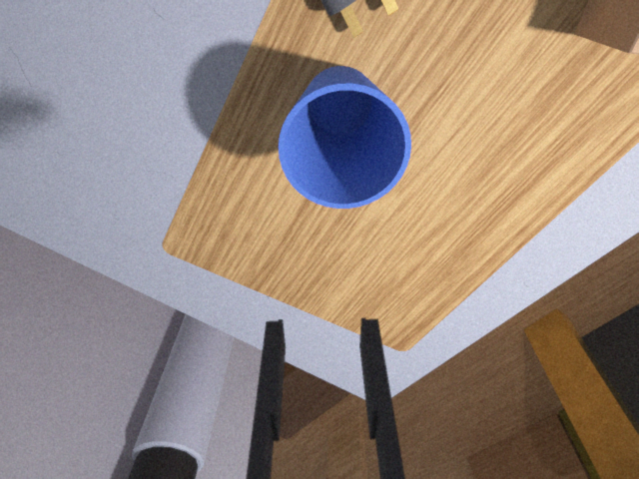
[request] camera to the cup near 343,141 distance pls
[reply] 27.3 cm.
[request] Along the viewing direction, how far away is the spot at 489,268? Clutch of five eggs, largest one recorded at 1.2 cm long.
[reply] 35.2 cm.
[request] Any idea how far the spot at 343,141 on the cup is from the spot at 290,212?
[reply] 7.7 cm.
